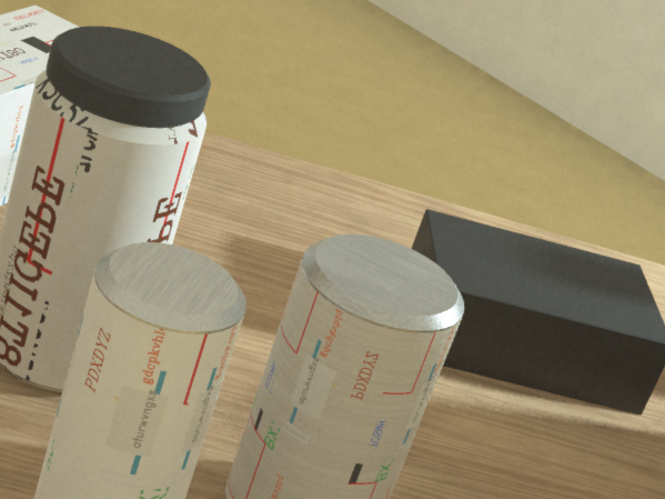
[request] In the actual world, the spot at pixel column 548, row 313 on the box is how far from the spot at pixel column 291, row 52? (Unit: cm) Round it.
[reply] 268 centimeters.
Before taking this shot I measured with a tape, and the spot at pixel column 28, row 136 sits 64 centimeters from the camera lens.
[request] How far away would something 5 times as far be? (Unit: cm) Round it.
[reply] 320 centimeters.
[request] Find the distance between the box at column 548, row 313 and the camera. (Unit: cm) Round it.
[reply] 79 centimeters.
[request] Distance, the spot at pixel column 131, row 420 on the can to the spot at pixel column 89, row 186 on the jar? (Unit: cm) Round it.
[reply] 14 centimeters.
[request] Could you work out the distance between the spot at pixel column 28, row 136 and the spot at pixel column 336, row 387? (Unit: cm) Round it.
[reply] 17 centimeters.
